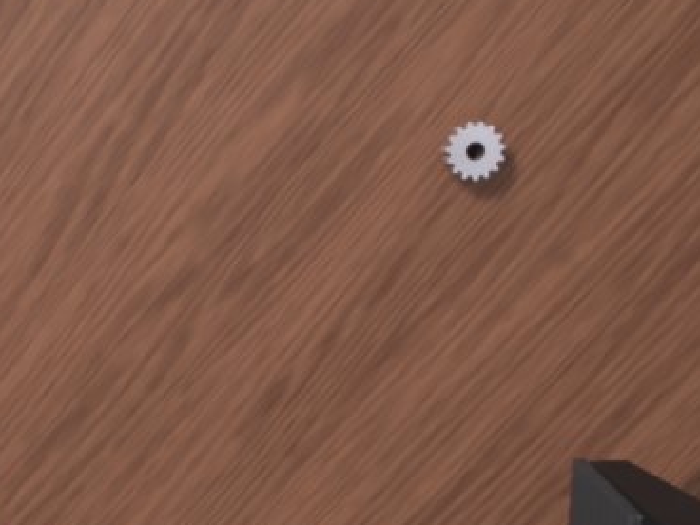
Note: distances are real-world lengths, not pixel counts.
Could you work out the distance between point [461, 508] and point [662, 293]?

133 mm

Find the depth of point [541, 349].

336 mm

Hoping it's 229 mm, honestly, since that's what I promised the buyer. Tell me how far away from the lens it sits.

336 mm

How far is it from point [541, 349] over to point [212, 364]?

149 mm

